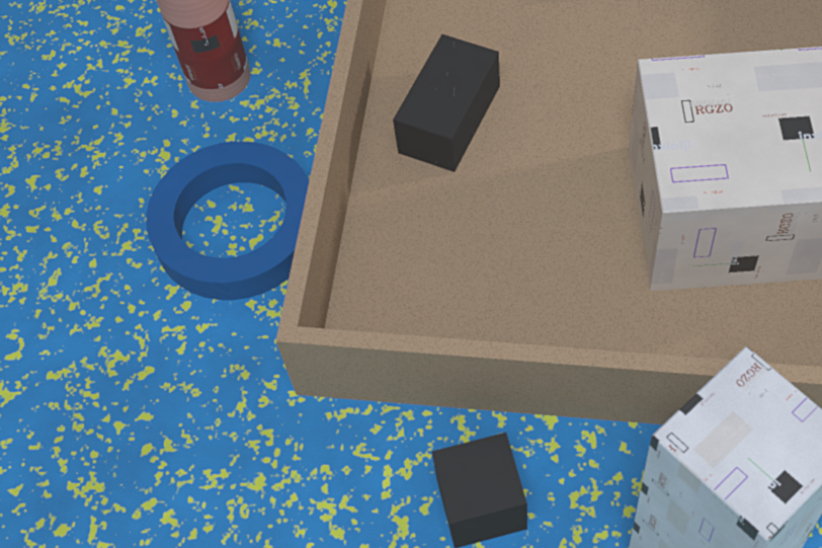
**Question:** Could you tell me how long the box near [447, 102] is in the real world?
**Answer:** roughly 92 millimeters

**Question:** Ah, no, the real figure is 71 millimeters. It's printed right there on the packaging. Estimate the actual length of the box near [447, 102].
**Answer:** 71 millimeters

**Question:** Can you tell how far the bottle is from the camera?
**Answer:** roughly 667 millimeters

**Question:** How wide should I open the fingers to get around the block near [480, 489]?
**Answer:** roughly 36 millimeters

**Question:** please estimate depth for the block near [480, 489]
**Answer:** roughly 564 millimeters

